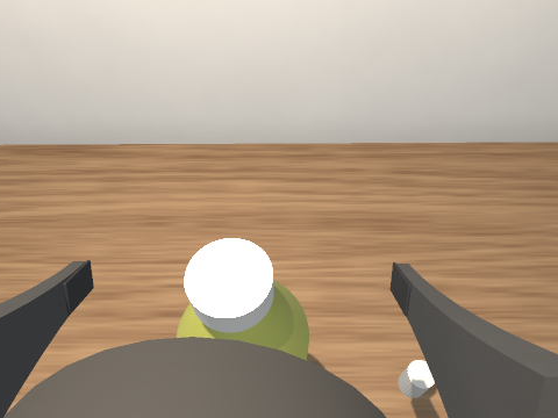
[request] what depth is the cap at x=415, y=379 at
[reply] 267 mm.
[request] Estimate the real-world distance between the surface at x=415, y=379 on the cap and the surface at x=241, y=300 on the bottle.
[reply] 189 mm.
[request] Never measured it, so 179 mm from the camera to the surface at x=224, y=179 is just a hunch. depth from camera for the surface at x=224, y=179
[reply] 410 mm.
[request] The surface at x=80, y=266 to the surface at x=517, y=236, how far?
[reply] 364 mm.
